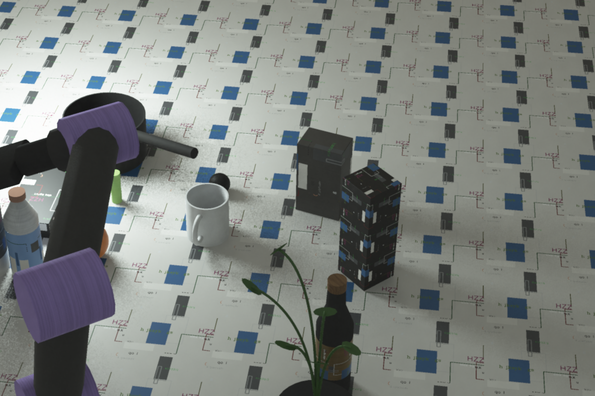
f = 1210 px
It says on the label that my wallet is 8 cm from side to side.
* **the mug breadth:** 8 cm
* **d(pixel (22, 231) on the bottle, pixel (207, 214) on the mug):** 34 cm
